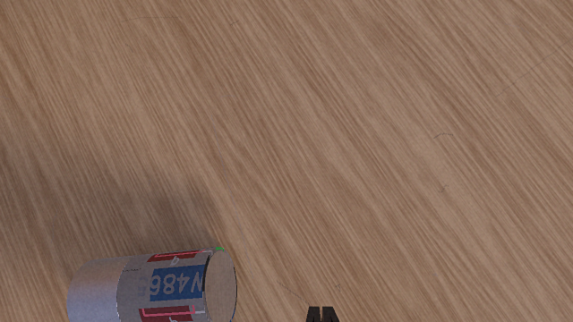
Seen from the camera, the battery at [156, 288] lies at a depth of 0.16 metres.
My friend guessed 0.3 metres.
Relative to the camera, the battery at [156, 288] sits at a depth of 0.16 metres.
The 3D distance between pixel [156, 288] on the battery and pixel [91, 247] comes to 0.068 metres.
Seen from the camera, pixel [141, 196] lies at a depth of 0.205 metres.
